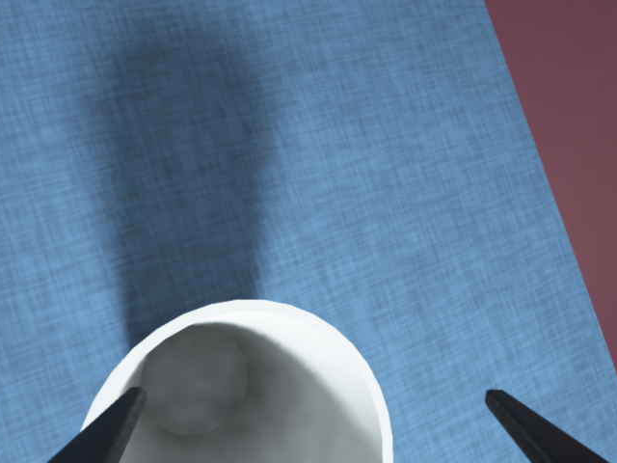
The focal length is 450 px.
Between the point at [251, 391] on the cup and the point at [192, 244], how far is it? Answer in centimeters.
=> Around 7.7 centimeters, point to point.
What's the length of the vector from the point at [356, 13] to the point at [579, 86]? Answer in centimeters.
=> Roughly 158.5 centimeters.
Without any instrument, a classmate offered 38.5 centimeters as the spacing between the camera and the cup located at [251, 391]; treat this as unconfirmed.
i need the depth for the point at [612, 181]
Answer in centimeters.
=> Looks like 156 centimeters.
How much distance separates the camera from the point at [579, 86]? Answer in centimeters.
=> Roughly 156.1 centimeters from the viewpoint.
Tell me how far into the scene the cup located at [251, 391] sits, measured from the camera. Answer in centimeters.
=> The depth is 21.5 centimeters.
